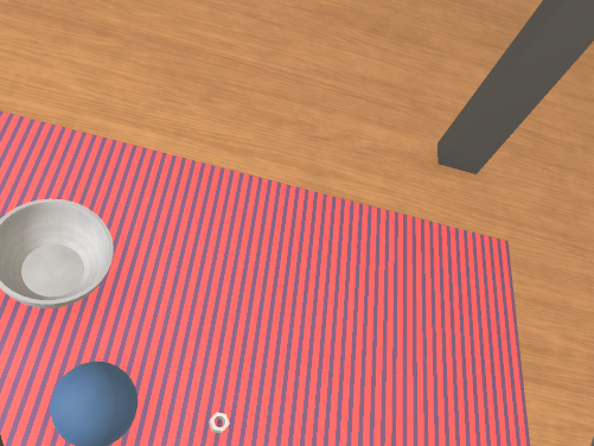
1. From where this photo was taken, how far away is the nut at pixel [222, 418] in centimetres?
45.4 centimetres
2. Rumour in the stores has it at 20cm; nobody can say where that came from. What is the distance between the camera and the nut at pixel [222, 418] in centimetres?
45.4 centimetres
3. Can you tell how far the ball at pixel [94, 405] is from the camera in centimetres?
38.4 centimetres
